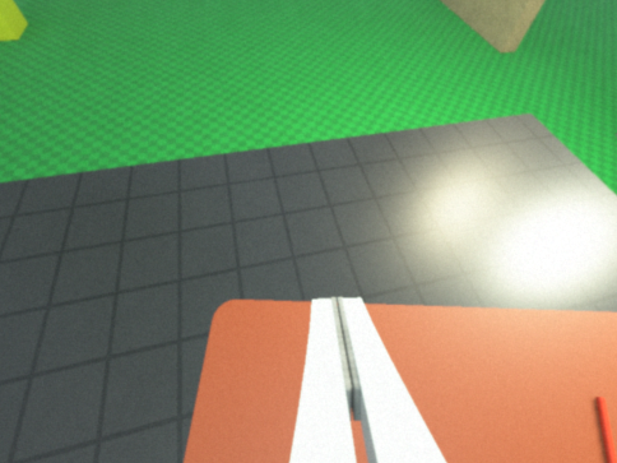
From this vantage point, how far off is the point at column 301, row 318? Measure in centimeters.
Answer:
24.1 centimeters
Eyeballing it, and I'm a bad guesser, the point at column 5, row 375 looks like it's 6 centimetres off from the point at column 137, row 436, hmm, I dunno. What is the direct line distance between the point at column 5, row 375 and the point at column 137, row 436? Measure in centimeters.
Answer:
9.9 centimeters
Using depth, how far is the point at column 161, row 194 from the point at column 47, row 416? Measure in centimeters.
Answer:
17.4 centimeters
